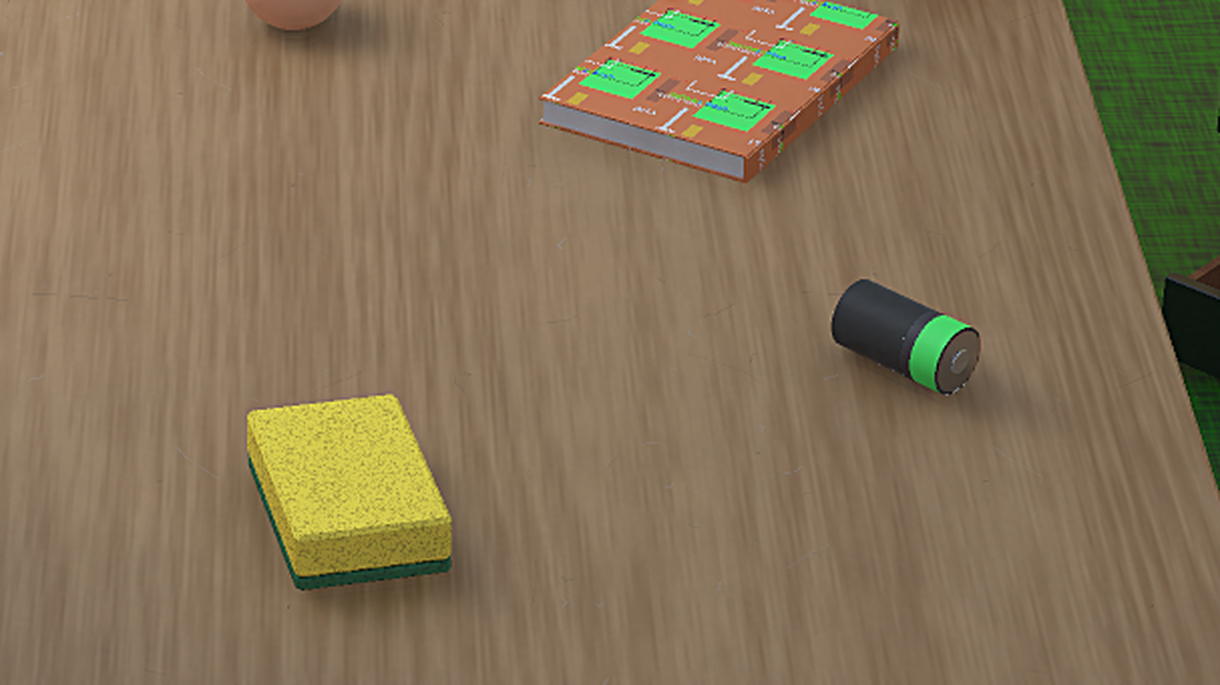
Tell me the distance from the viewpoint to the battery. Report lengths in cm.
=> 202 cm
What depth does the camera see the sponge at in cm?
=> 191 cm
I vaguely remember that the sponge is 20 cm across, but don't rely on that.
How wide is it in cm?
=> 7 cm
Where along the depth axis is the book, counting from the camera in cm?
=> 226 cm
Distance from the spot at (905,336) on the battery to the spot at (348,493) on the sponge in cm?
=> 28 cm
